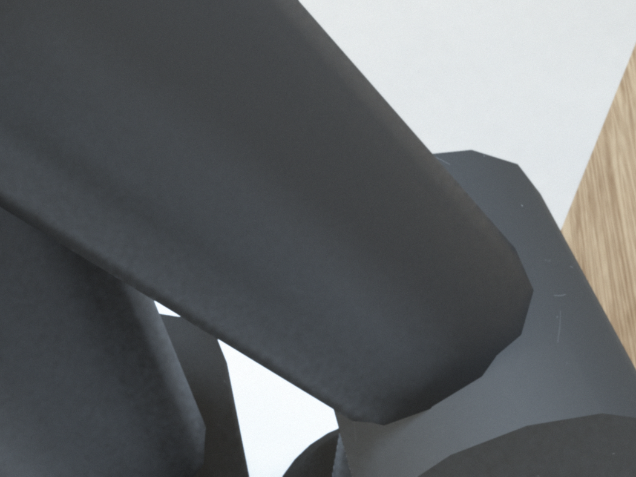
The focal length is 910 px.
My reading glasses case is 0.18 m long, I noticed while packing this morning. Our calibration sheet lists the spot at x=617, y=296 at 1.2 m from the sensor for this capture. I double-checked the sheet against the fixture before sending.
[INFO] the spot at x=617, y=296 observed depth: 1.2 m
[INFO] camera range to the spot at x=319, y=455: 0.37 m
